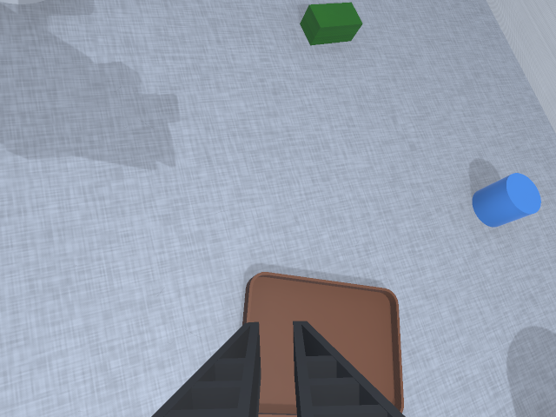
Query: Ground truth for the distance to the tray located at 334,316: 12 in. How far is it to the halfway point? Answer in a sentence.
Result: Going by the figure you gave, it's 6 in.
